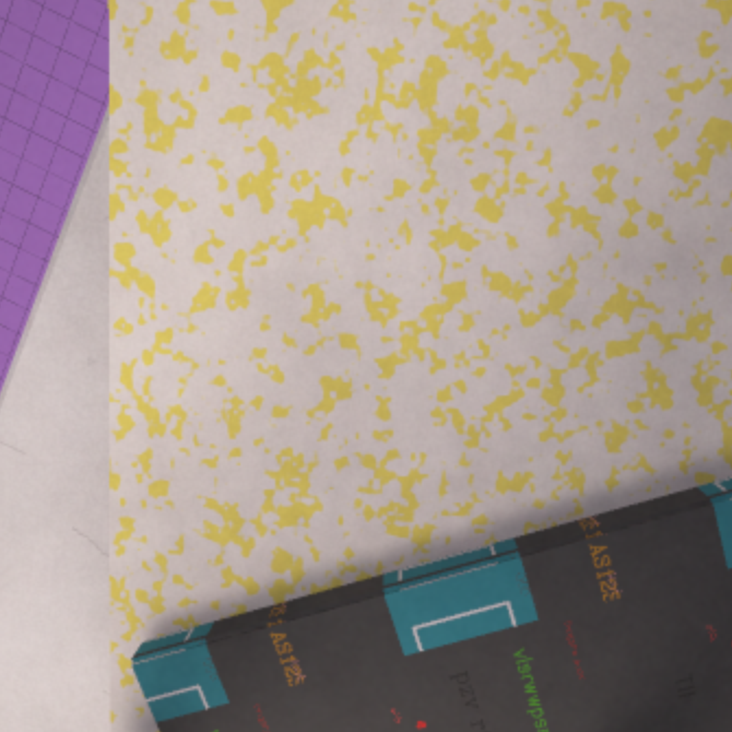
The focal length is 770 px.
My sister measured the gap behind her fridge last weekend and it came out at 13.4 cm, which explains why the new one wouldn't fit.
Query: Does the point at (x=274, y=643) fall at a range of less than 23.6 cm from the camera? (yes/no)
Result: yes
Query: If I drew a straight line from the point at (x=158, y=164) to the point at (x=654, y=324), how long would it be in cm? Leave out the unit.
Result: 10.5
